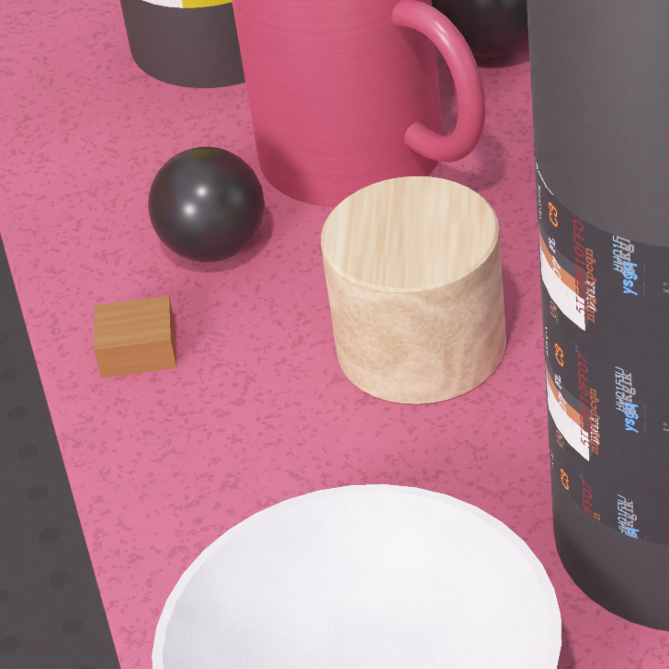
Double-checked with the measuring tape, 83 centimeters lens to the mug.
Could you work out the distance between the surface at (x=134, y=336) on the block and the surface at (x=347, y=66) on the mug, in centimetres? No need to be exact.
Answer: 14 centimeters
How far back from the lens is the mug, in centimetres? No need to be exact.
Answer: 83 centimeters
